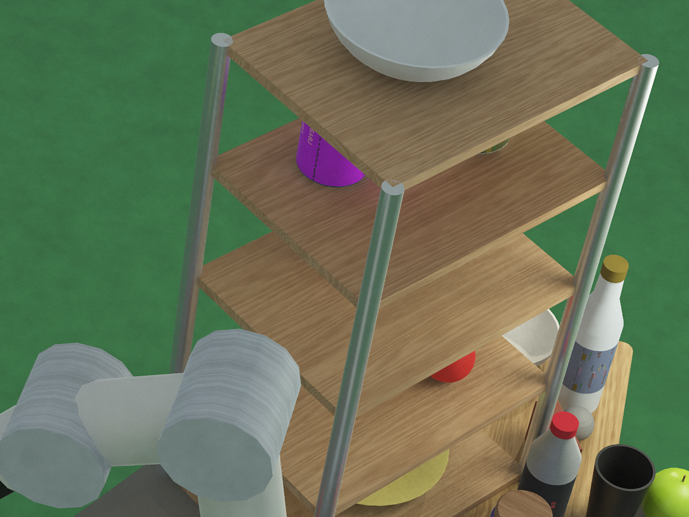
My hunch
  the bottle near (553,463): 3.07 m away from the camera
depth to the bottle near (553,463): 2.54 m.
